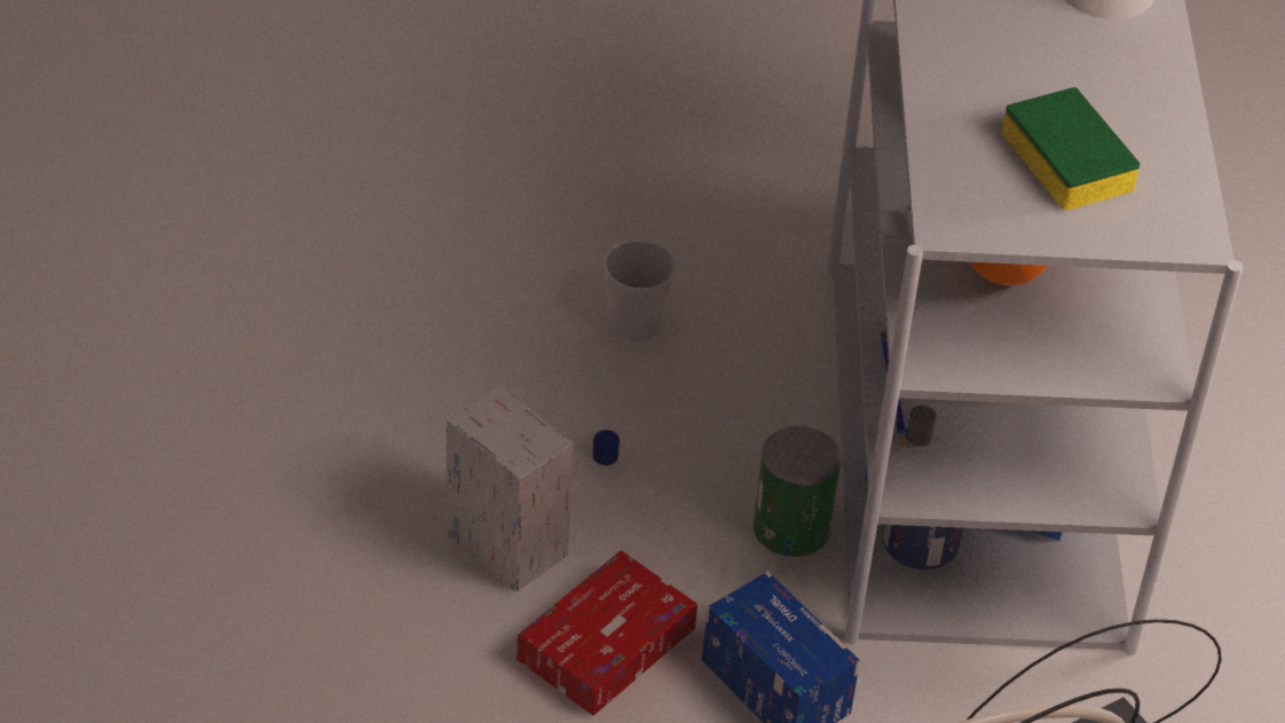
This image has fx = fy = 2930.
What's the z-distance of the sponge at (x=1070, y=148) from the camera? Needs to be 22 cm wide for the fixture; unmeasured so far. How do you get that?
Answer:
Actual span ≈ 7.8 cm
Opposite edges: (1035, 176), (1104, 120)
Span in the image = √((1104 − 1035)² + (176 − 120)²) = 89 px
Distance = focal length × actual span / span in the image = 2930 × 7.8 / 89 = 256.8 cm
